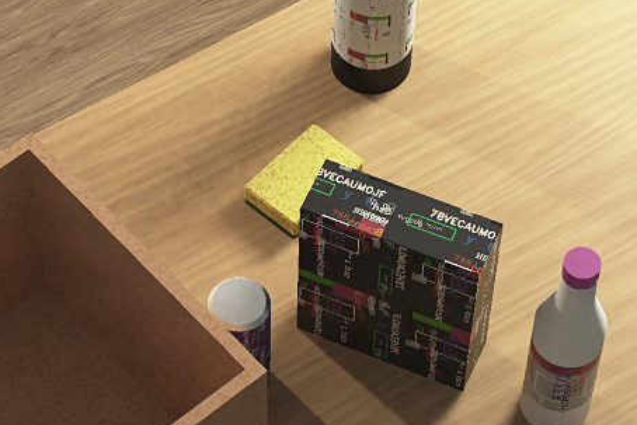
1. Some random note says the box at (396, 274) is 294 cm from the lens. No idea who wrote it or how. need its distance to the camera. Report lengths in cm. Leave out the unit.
222
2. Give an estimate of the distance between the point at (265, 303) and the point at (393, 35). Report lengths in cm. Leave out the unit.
34
